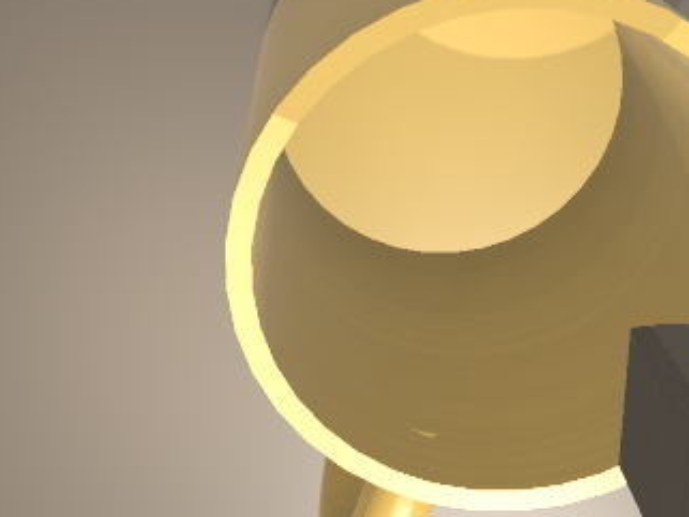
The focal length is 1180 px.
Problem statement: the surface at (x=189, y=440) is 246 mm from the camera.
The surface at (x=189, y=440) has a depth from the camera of 246 mm.
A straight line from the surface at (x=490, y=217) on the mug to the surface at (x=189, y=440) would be 78 mm long.
